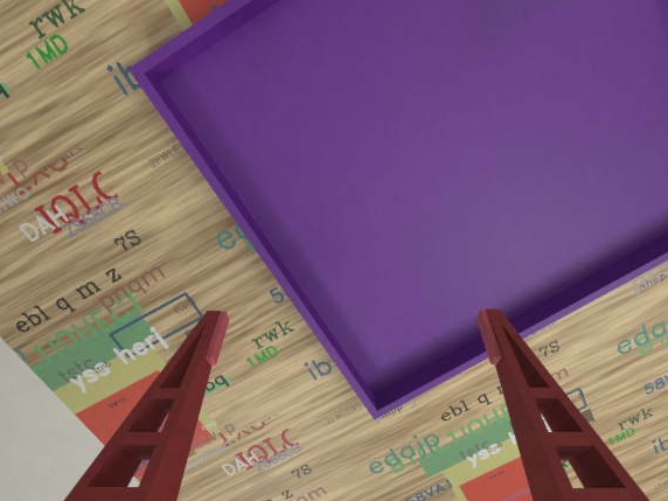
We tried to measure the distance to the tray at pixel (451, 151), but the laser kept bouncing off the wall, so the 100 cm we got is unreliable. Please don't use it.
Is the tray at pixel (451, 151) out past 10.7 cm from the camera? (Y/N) Y
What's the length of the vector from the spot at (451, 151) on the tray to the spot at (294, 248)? Approximately 9.4 cm
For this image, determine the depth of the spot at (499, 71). Approximately 16.3 cm
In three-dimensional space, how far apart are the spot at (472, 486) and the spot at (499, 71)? Approximately 26 cm
